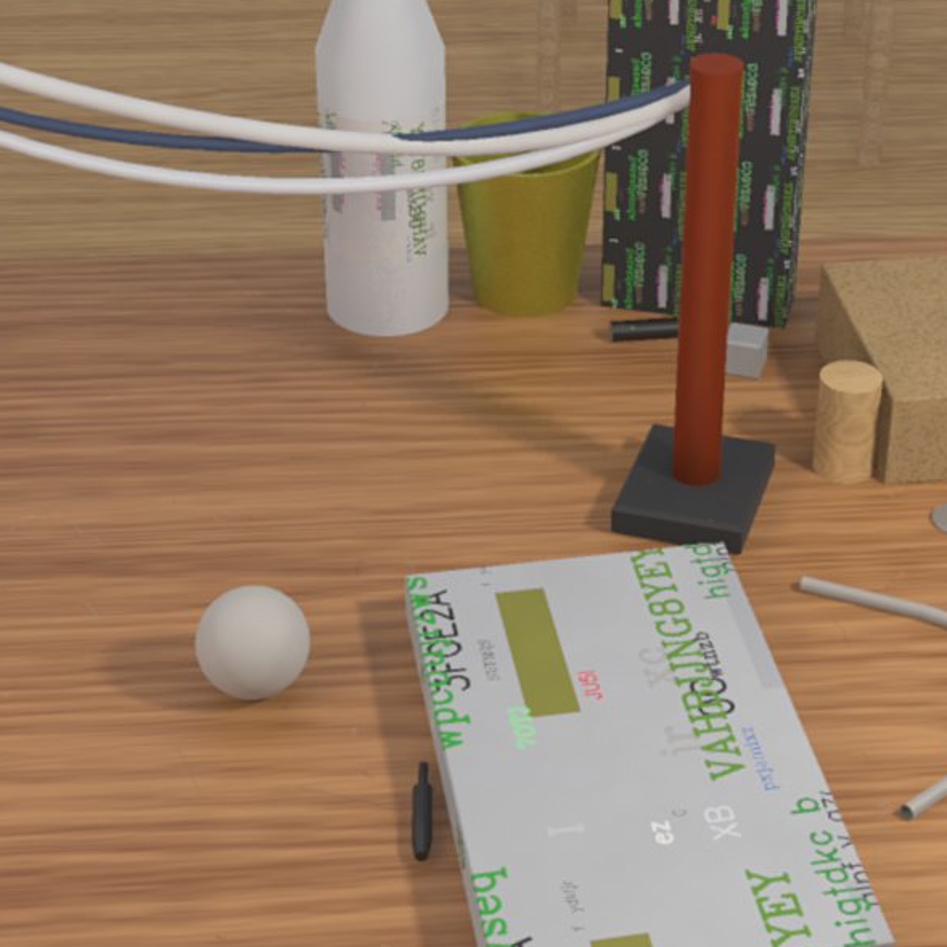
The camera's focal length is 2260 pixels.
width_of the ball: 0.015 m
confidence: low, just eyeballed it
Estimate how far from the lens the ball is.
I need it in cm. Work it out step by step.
Physical span: about 4.1 cm
Endpoints: (196, 642), (309, 642)
Span in pixels = 309 - 196 = 113 px
Distance = focal length * physical span / span in pixels = 2260 * 4.1 / 113 = 82.0 cm
